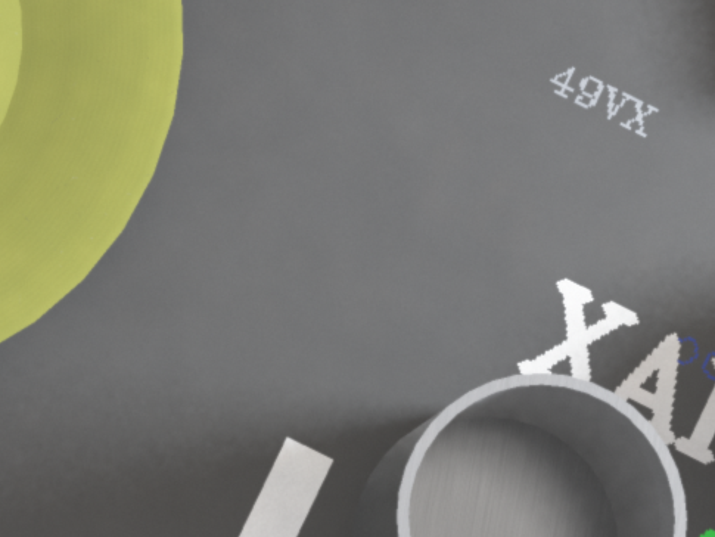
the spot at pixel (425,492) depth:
6.7 feet
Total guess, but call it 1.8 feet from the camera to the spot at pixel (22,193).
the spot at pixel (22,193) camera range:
6.7 feet
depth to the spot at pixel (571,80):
6.8 feet
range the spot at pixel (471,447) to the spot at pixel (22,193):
0.5 feet
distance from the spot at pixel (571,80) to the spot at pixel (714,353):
0.3 feet
